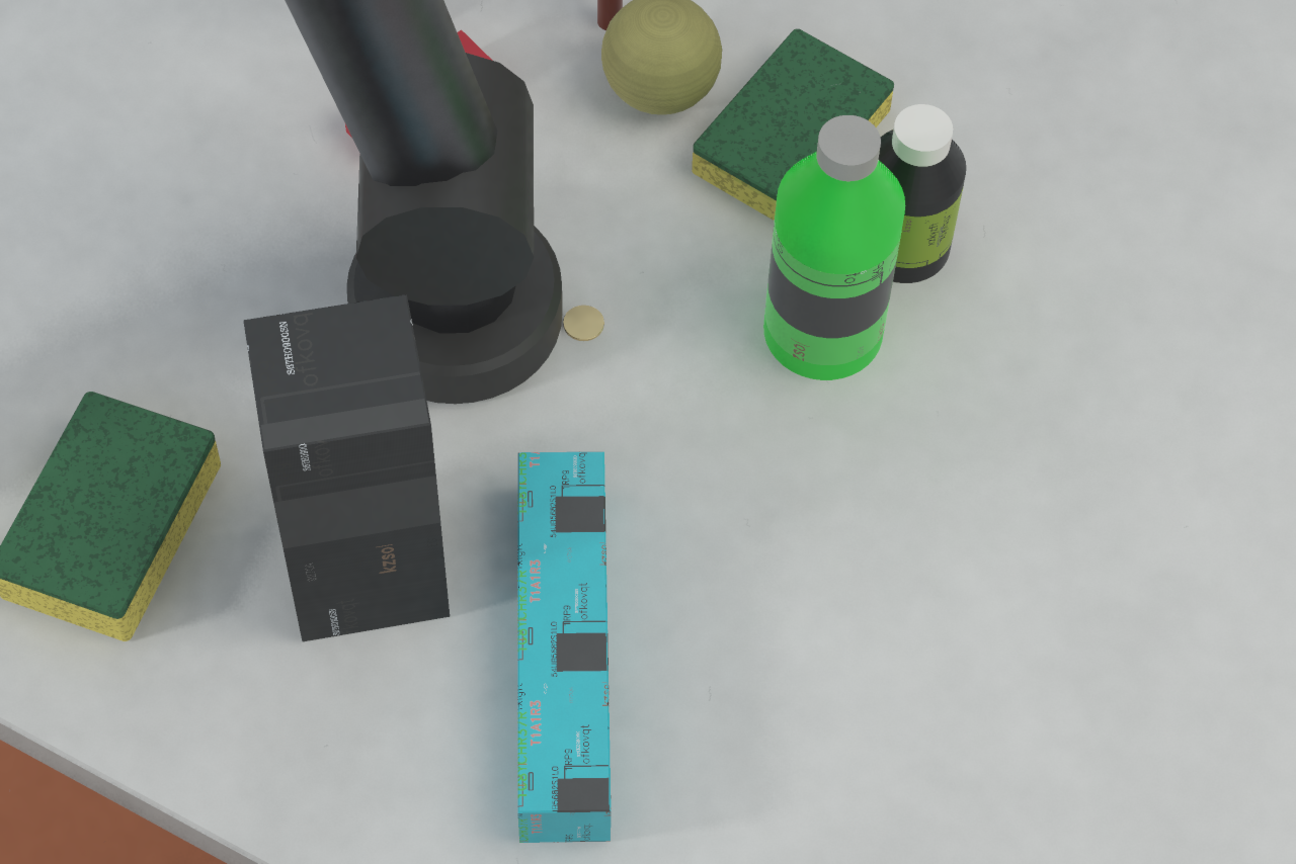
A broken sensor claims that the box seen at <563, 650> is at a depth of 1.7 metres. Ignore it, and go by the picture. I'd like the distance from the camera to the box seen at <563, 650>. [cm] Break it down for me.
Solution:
True size ≈ 4.3 cm
Edge pixels: (518, 647), (607, 646)
Apparent size = √((607 − 518)² + (647 − 646)²) = 89 px
Focal length ≈ 2710 px
Depth = focal length × true size ÷ apparent size = 2710 × 4.3 ÷ 89 = 130.9 cm
